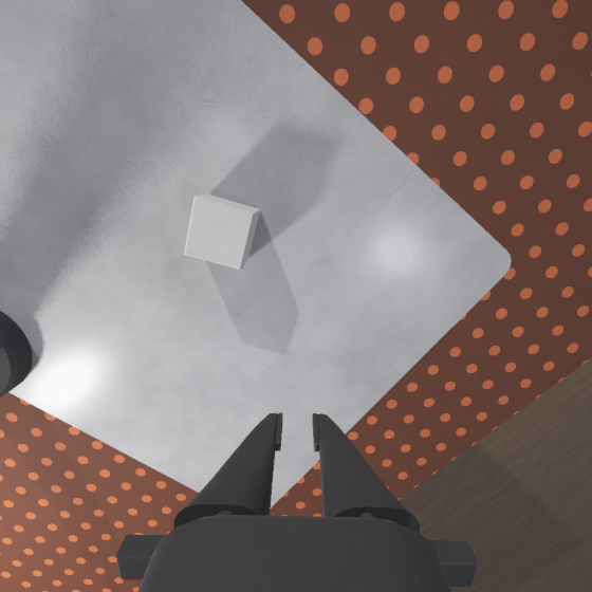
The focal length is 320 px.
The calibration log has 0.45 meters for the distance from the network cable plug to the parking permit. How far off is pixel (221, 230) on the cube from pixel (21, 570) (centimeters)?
47.6 cm

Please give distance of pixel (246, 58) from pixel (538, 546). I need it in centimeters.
249.6 cm

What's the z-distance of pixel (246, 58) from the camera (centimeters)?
21.7 cm

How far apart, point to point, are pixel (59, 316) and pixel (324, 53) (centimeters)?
29.2 cm

